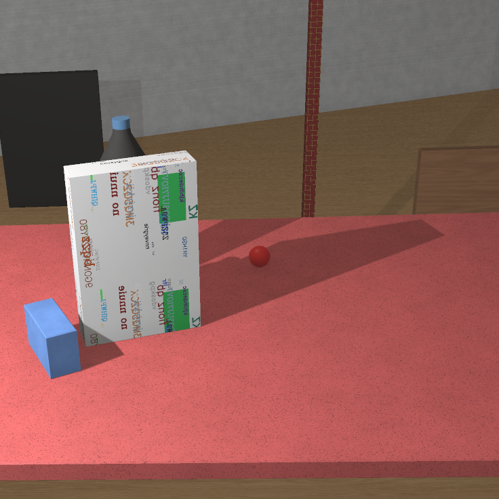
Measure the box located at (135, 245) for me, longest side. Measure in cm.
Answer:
Approximately 30 cm.
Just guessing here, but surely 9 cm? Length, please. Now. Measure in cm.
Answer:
Approximately 30 cm.
